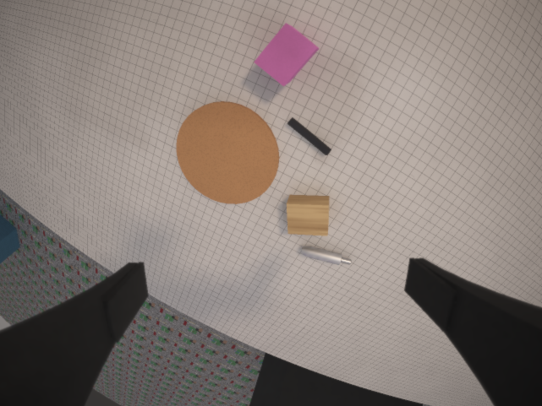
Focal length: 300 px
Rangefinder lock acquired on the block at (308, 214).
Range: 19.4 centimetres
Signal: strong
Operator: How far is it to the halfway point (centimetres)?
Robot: 9.7 centimetres
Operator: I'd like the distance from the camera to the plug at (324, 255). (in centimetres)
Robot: 21.4 centimetres
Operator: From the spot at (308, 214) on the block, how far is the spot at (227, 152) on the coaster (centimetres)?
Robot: 6.6 centimetres
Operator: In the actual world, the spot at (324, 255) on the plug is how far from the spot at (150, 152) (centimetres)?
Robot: 14.8 centimetres
